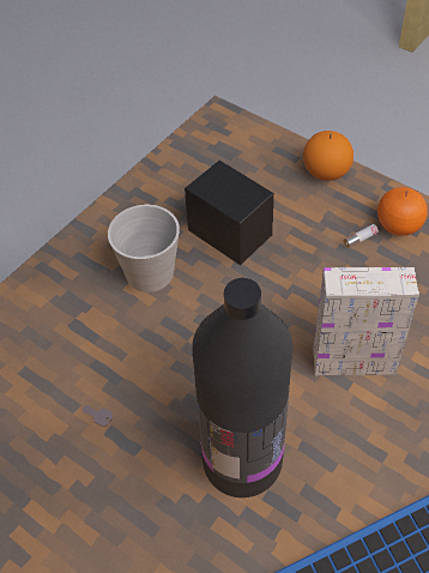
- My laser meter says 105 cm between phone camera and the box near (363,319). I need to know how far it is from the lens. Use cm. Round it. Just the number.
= 105
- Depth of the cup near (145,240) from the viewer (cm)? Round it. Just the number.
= 130
